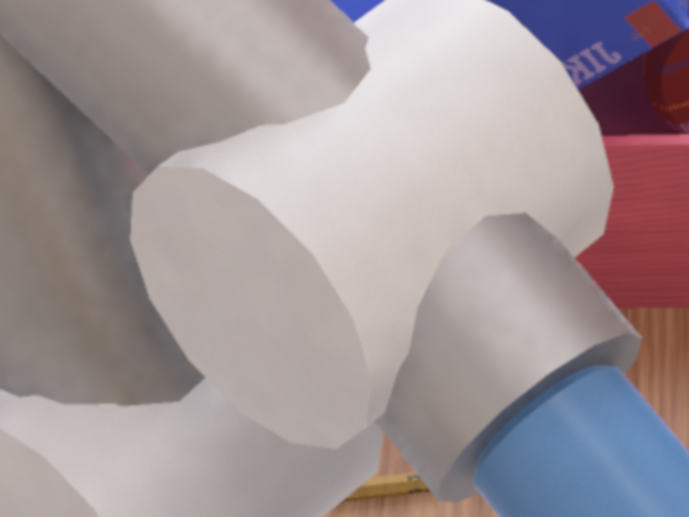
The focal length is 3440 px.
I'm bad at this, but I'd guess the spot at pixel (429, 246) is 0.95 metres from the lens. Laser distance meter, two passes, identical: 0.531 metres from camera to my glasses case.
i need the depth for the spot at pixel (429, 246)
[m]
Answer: 0.841 metres
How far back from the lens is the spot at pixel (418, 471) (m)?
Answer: 0.861 metres
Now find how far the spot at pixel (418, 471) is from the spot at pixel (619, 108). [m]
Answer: 0.439 metres
